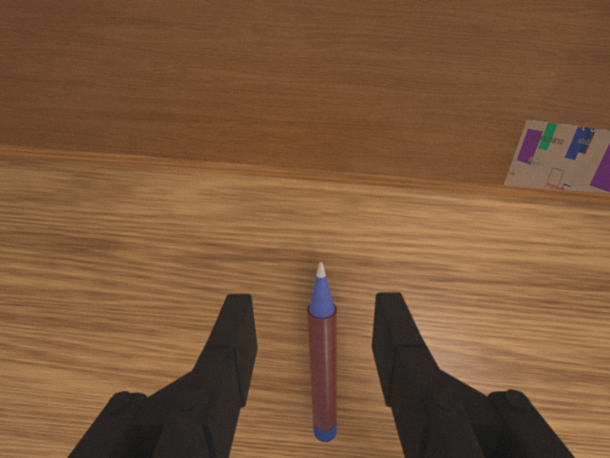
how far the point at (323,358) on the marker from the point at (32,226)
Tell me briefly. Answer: From the point at (323,358) on the marker to the point at (32,226) it is 0.189 m.
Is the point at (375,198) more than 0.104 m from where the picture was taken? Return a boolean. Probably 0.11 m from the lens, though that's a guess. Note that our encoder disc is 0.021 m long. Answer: True.
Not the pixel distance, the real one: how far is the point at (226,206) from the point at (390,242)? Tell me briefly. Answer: A string stretched from the point at (226,206) to the point at (390,242) would measure 0.093 m.
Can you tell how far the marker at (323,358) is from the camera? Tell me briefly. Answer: The marker at (323,358) is at a depth of 0.182 m.
